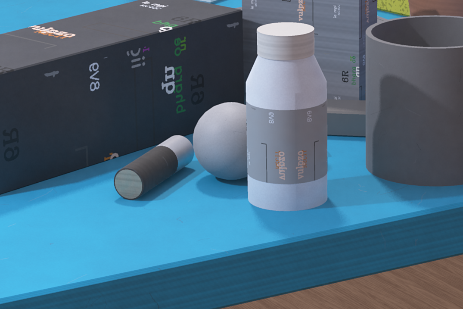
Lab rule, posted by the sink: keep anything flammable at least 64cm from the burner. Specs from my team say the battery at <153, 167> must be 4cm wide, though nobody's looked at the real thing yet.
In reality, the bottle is 4cm wide.
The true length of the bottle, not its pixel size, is 10cm.
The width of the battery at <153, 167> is 2cm.
